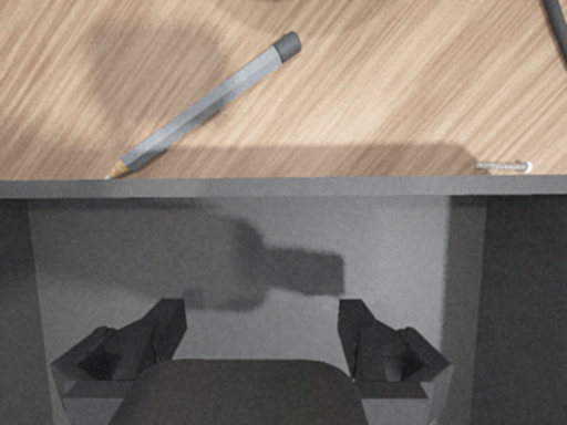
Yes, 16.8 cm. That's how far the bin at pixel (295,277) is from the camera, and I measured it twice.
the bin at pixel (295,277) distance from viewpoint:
16.8 cm
